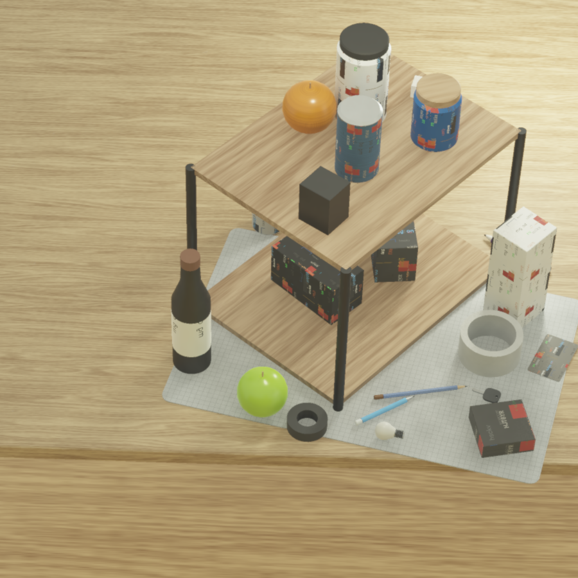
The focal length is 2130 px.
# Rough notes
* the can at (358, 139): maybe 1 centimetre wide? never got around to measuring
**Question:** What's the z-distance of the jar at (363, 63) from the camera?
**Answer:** Estimated at 313 centimetres.

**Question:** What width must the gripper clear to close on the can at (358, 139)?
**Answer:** I'd say 6 centimetres.

